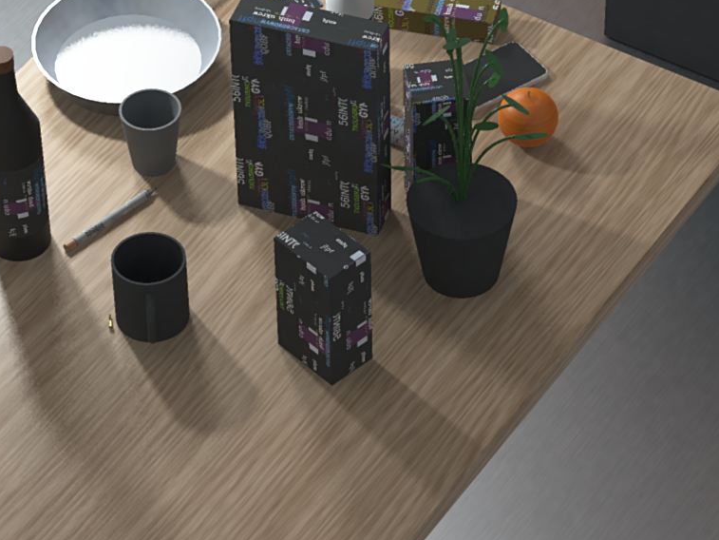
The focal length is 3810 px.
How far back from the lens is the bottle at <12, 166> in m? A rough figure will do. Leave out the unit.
4.5
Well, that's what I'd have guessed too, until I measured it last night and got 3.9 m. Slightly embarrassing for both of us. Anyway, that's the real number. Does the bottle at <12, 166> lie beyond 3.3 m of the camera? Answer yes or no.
yes
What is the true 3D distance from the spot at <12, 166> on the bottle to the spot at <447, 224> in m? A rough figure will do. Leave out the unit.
0.4
